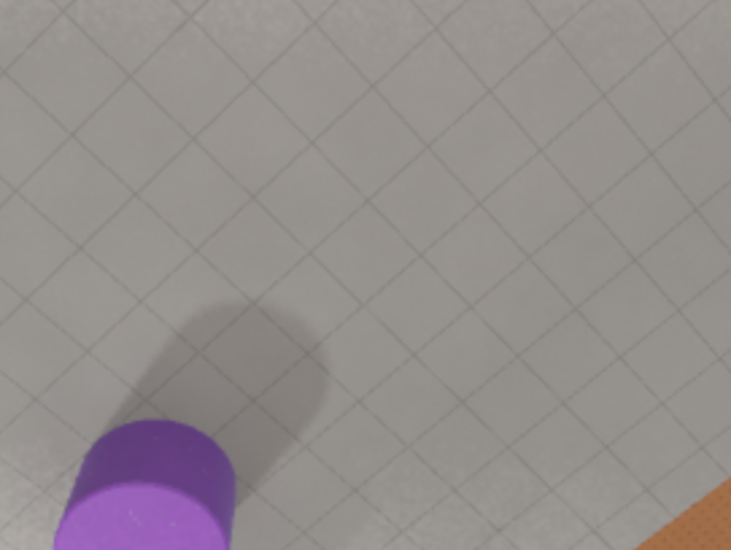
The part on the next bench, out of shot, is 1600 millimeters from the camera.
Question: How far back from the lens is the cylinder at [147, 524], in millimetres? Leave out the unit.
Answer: 221

